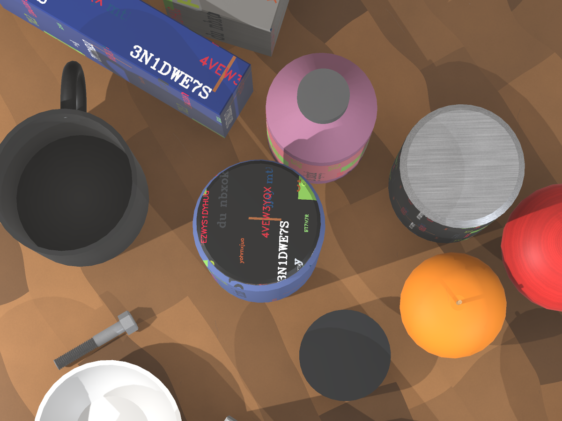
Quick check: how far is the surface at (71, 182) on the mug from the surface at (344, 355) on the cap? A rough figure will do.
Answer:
21 cm
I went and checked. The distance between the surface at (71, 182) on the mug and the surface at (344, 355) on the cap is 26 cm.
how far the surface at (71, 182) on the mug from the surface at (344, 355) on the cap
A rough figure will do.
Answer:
26 cm
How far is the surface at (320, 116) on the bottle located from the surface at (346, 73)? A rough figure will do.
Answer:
6 cm
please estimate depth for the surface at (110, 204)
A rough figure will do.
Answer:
133 cm
